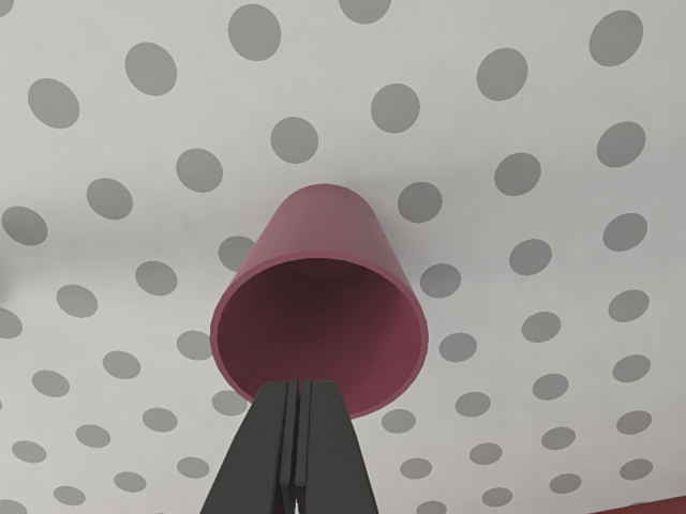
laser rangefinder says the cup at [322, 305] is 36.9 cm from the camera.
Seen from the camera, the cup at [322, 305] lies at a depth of 36.9 cm.
